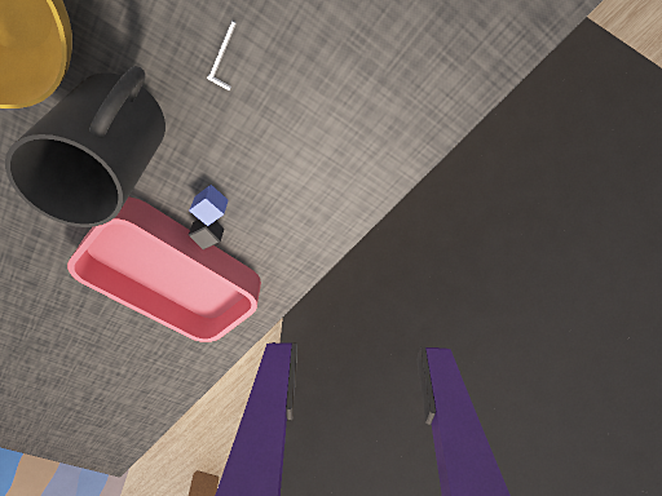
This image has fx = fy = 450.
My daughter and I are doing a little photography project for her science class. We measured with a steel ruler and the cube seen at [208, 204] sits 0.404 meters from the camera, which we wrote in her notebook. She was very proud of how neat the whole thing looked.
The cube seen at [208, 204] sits 0.404 meters from the camera.
